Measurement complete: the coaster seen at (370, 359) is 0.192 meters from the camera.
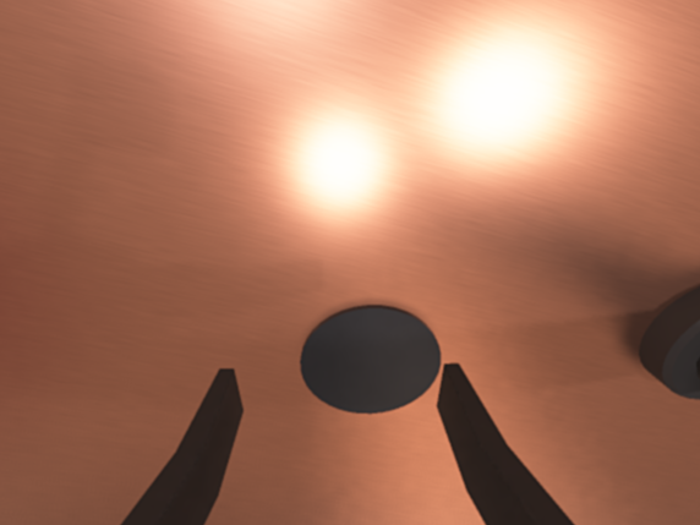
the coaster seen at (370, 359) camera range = 0.192 meters
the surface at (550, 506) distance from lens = 0.059 meters
